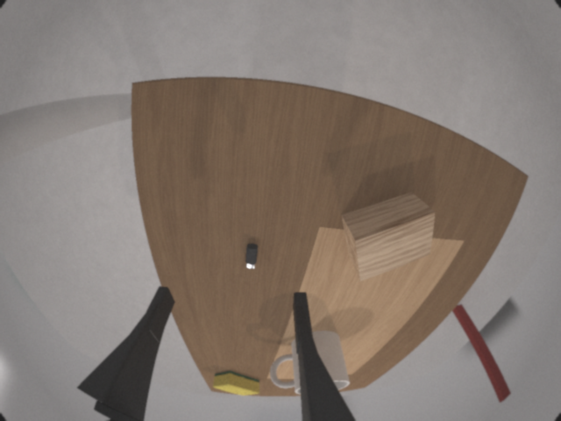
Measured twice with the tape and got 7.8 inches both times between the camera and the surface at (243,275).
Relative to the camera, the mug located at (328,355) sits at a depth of 8.7 inches.
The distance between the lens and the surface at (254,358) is 11.7 inches.
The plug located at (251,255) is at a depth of 6.9 inches.
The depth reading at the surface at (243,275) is 7.8 inches.
